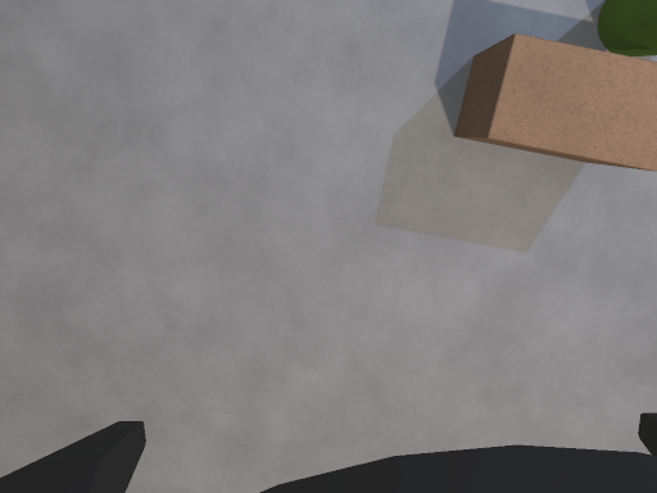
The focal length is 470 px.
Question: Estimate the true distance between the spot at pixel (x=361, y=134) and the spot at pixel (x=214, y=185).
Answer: around 14.2 cm

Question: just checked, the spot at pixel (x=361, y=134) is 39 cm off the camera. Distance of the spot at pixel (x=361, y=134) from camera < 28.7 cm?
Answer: no

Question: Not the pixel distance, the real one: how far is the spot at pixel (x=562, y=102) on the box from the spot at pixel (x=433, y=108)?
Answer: around 11 cm

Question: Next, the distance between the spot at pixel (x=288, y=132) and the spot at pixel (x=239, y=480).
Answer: around 34.1 cm

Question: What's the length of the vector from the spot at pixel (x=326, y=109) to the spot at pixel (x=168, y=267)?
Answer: around 19.4 cm

